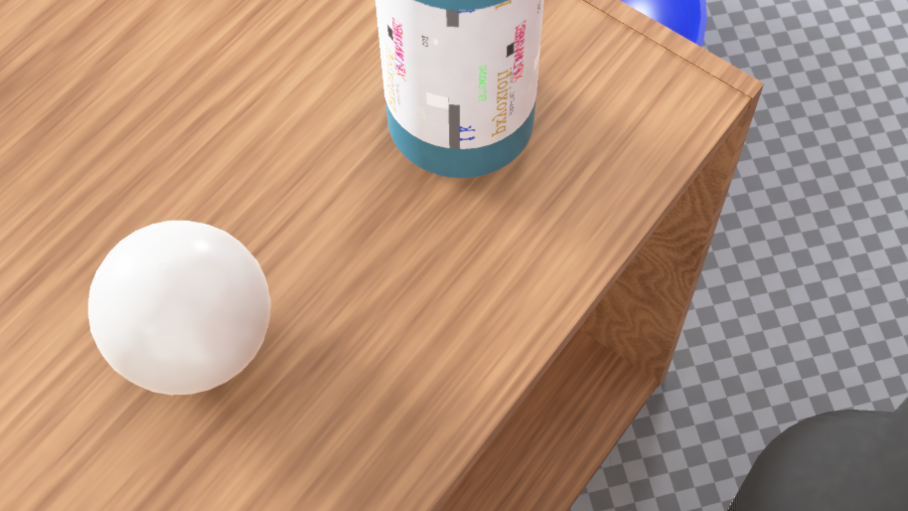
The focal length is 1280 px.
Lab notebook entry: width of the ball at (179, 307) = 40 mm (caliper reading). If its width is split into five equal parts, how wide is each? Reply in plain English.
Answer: It works out to 8 mm.
